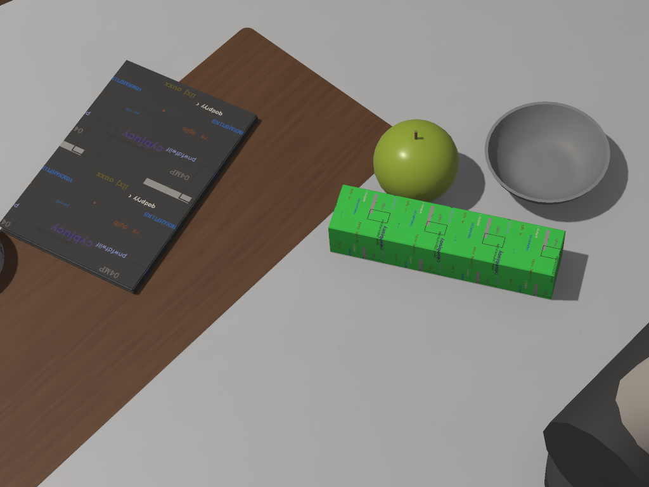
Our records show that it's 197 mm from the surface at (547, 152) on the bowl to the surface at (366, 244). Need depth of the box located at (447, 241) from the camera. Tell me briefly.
It's 1348 mm away.

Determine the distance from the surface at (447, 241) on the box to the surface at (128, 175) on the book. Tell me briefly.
301 mm

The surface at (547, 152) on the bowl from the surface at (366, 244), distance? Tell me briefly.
197 mm, as you mentioned.

